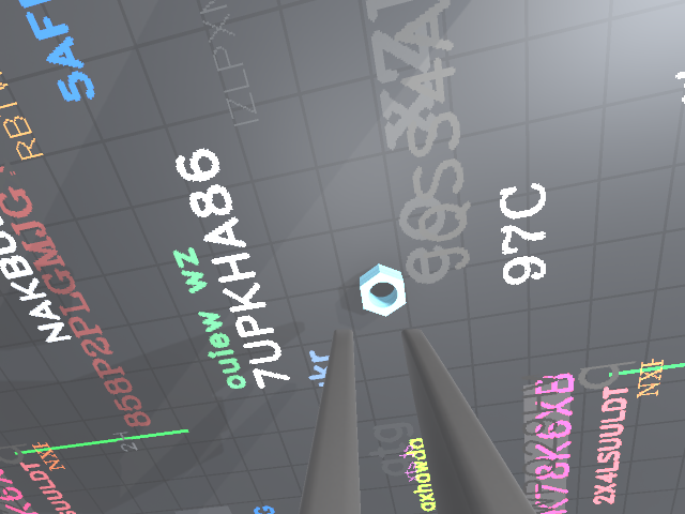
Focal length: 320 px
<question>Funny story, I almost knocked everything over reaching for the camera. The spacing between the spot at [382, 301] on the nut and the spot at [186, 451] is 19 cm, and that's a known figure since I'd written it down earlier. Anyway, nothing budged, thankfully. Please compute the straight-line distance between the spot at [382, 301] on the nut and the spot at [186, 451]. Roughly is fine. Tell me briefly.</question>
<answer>It's 19 cm, as stated.</answer>
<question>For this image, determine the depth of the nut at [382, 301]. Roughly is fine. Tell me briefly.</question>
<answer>That's 18 cm.</answer>
